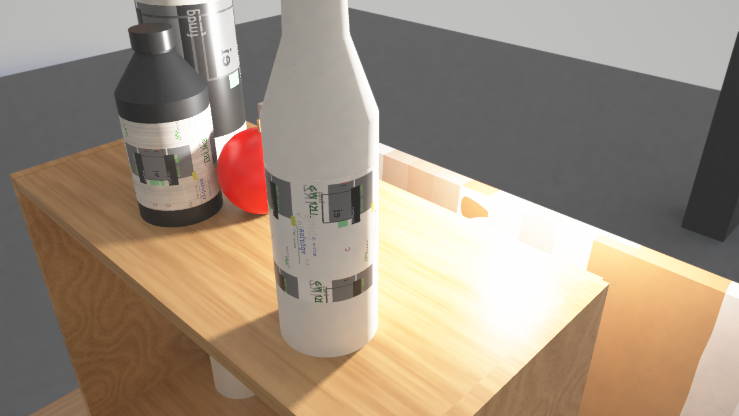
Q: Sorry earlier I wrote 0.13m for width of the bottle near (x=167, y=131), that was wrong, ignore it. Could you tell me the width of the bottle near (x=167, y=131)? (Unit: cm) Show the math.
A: Distance ~ 45.8 cm
Endpoints: (122, 133), (211, 114)
Size in pixels = sqrt((211 - 122)**2 + (133 - 114)**2) = 91 px
Focal length ~ 630 px
True size = distance * size in pixels / focal length = 45.8 * 91 / 630 = 6.6 cm
